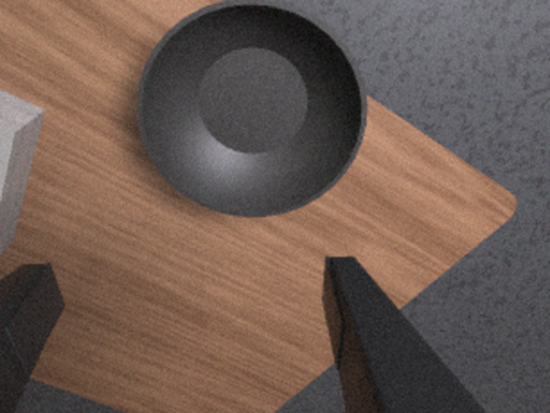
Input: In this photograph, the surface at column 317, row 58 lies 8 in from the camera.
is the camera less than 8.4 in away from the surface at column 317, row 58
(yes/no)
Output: Yes.
